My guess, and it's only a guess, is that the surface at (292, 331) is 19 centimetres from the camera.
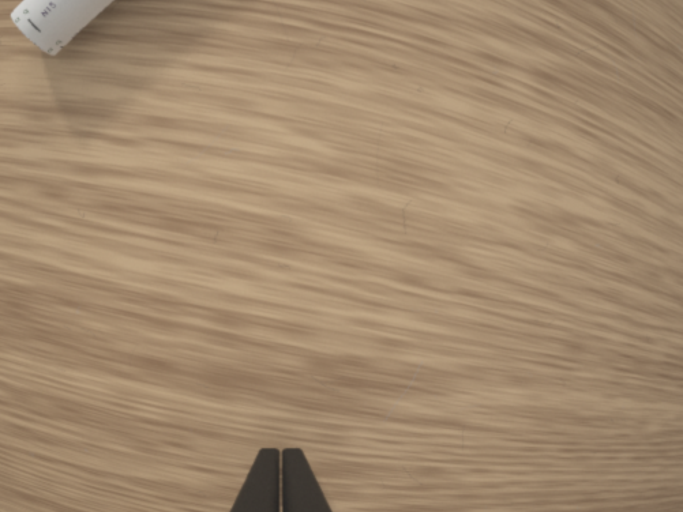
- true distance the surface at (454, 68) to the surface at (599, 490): 20.6 centimetres.
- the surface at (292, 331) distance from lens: 14.5 centimetres.
